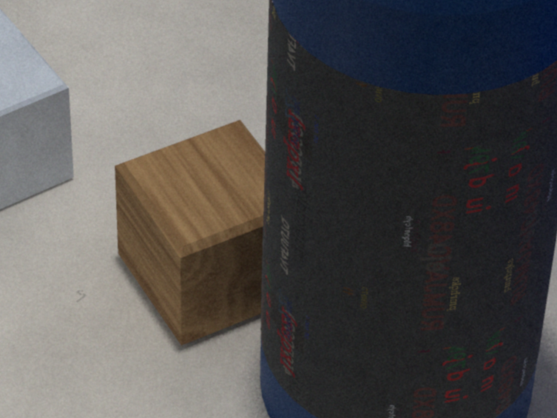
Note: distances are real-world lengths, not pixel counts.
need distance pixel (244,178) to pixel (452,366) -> roughly 0.069 meters
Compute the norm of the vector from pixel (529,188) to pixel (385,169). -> roughly 0.029 meters
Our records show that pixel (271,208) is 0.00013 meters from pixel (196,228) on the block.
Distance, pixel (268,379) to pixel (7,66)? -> roughly 0.094 meters
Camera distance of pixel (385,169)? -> roughly 0.413 meters
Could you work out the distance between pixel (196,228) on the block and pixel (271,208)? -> I think there's been a mix-up: it looks like 0.04 meters, not 0.00013 meters.
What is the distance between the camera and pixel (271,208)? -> roughly 0.447 meters
